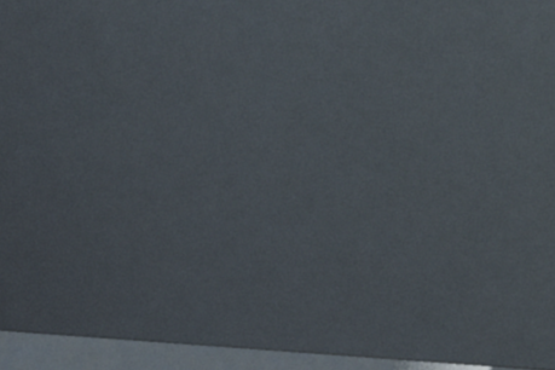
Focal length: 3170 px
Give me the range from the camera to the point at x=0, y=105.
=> roughly 34.4cm
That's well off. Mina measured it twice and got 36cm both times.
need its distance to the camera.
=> 36cm
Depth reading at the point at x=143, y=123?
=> roughly 35.8cm
